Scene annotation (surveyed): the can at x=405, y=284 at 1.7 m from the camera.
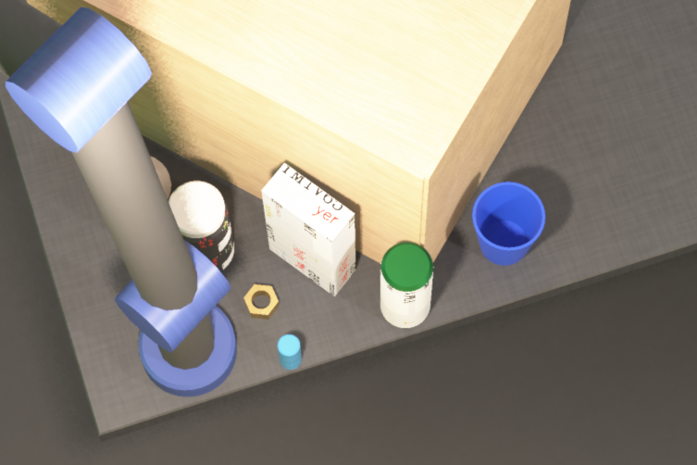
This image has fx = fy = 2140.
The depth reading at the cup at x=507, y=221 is 1.83 m.
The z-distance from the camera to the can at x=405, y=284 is 1.7 m.
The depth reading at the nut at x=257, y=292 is 1.8 m.
